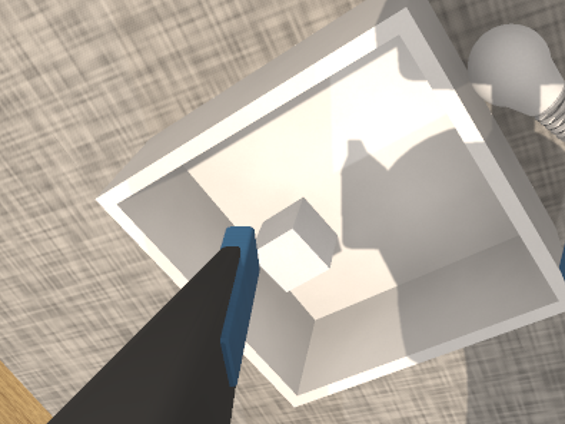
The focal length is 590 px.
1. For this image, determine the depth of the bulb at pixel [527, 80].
approx. 18.8cm
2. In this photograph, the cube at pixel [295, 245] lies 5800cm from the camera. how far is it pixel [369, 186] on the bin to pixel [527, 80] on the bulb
approx. 8.4cm
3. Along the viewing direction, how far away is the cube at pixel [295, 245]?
I think there's been a mix-up: it looks like 24.7cm, not 5800cm.
